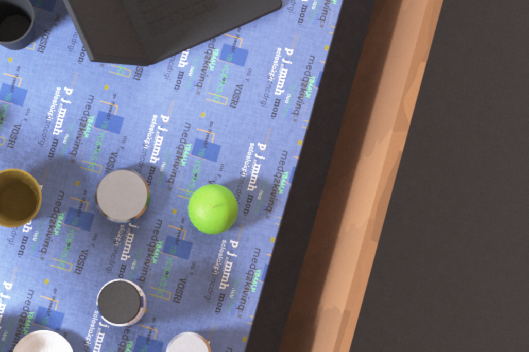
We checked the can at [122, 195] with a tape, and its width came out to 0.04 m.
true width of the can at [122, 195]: 0.04 m.
